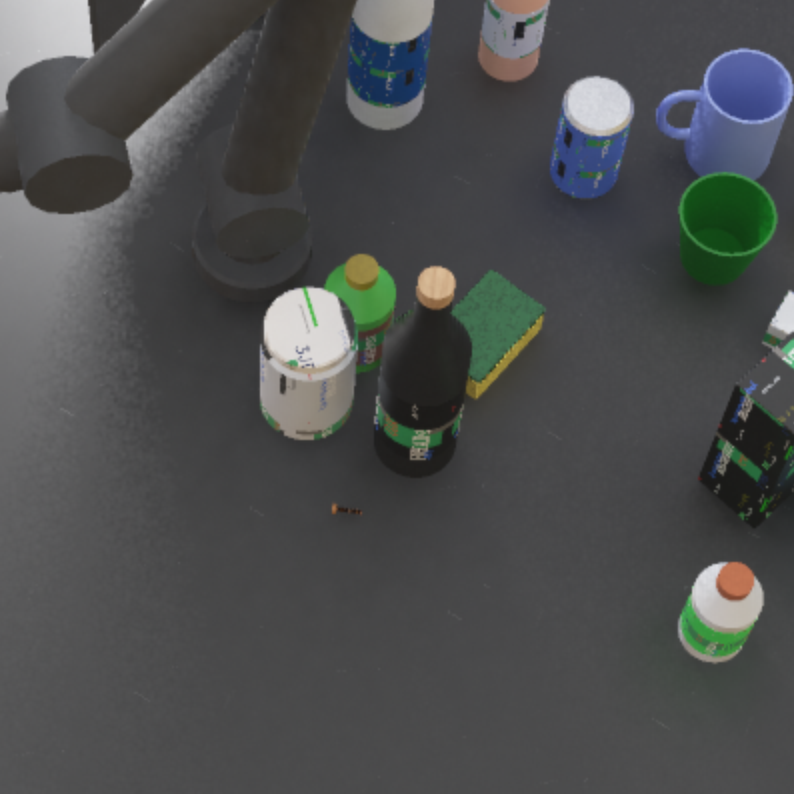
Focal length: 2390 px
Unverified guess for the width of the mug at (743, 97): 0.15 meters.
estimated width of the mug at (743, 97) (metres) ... 0.12
